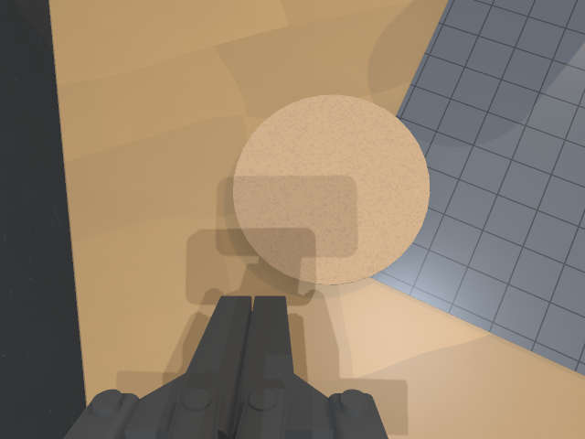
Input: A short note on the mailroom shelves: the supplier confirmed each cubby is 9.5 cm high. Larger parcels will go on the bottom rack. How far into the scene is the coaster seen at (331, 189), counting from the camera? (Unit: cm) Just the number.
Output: 21
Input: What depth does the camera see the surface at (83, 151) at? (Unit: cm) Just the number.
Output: 23.7
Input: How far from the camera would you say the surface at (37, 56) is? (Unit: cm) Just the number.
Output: 45.1
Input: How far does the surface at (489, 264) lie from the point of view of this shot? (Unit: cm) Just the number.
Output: 19.8
